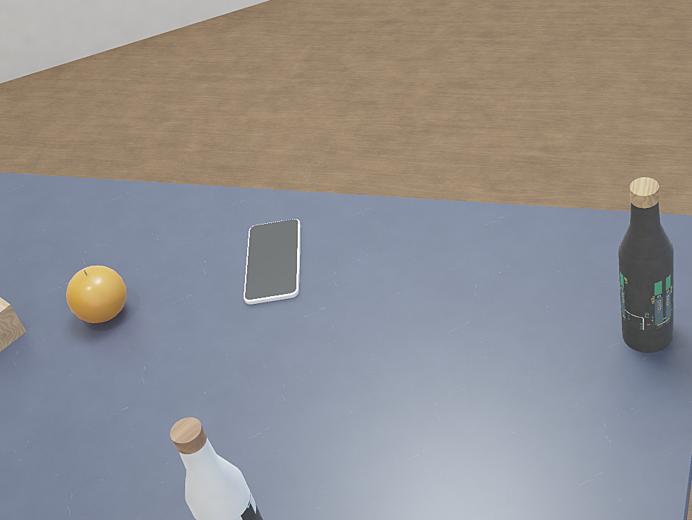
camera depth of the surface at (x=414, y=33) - 3174 mm
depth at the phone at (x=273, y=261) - 1511 mm
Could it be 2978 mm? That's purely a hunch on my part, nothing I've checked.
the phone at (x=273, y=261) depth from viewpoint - 1511 mm
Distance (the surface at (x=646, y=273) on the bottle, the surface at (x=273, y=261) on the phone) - 540 mm
